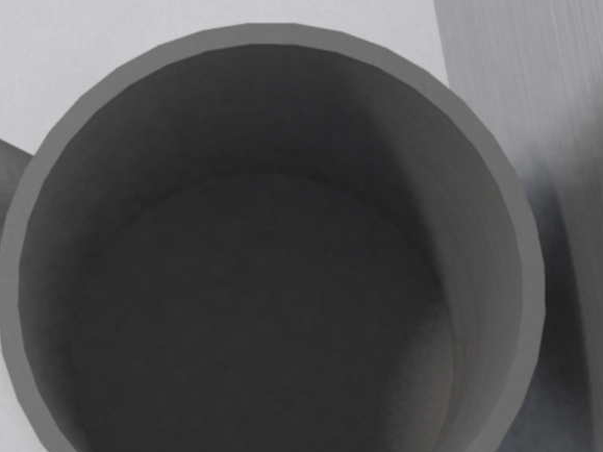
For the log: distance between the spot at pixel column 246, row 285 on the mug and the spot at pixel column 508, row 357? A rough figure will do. 3in
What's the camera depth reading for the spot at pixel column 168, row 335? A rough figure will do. 13in
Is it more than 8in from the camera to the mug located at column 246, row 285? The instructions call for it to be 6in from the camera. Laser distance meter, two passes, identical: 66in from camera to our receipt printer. yes
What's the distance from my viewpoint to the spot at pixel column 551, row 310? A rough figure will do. 11in
